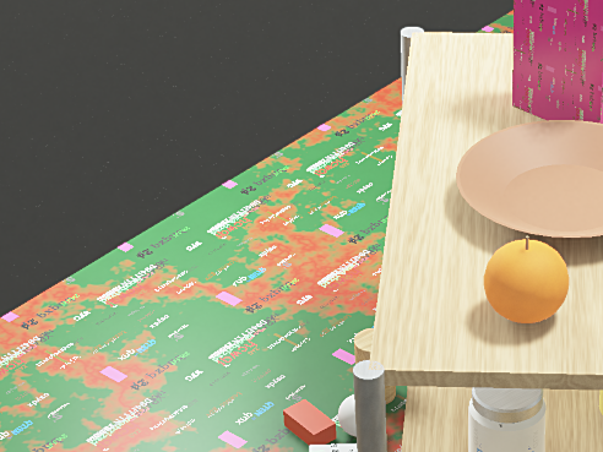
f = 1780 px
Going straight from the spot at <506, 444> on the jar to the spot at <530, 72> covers 1 foot.
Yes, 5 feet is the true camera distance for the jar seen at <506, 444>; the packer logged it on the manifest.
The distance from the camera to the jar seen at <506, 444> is 5 feet.
